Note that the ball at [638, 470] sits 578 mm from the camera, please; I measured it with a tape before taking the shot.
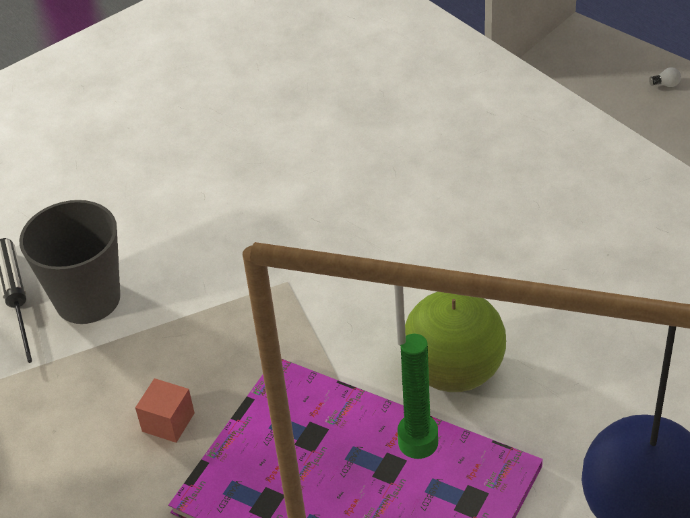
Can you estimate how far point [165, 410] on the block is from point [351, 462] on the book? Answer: 154 mm.
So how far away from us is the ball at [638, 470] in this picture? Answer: 578 mm.
